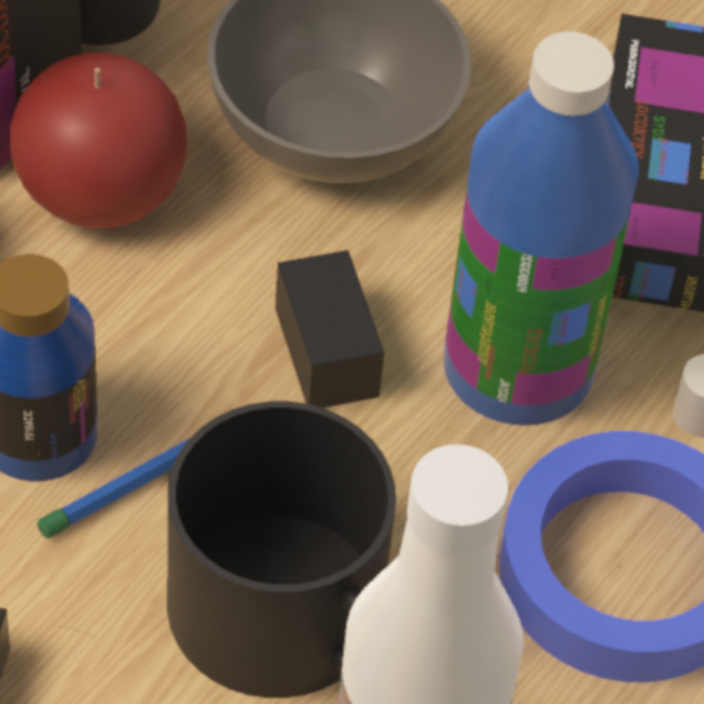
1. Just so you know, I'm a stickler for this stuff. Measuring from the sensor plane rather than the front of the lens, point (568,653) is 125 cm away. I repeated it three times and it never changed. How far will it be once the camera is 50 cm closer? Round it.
75 cm.
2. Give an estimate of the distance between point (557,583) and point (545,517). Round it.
About 5 cm.
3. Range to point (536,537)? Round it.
About 126 cm.
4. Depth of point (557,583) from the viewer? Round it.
About 125 cm.
